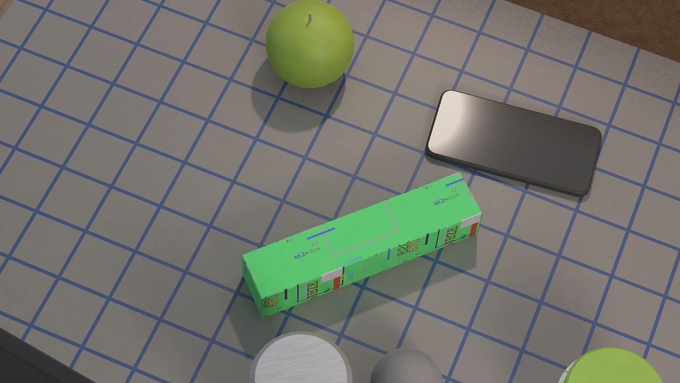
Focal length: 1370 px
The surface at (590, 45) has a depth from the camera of 1253 mm.
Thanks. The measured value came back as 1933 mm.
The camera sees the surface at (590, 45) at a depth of 1933 mm.
